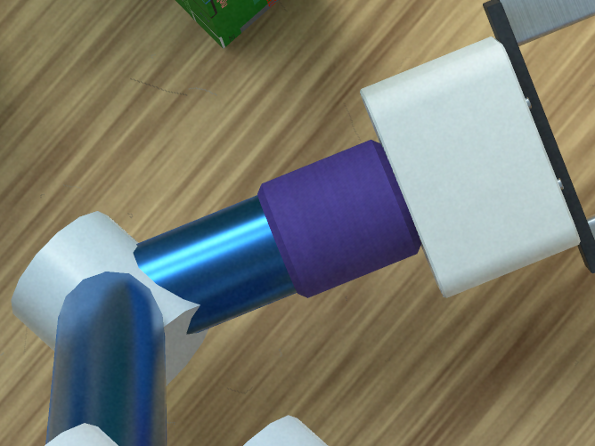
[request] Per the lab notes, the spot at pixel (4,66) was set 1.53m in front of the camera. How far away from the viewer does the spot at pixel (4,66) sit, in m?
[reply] 1.53m
